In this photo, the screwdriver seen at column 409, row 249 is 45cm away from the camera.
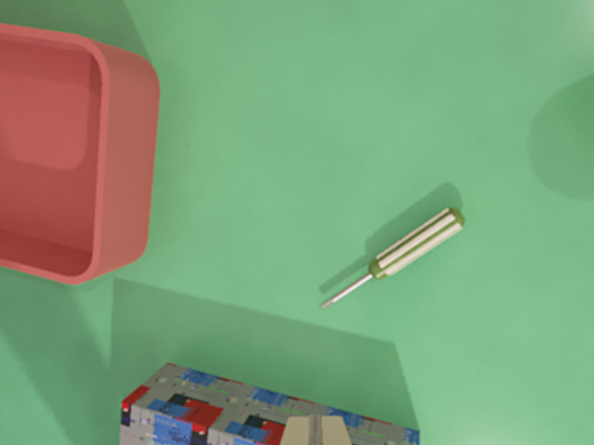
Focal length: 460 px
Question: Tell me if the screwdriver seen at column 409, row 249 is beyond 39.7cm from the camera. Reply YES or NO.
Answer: YES

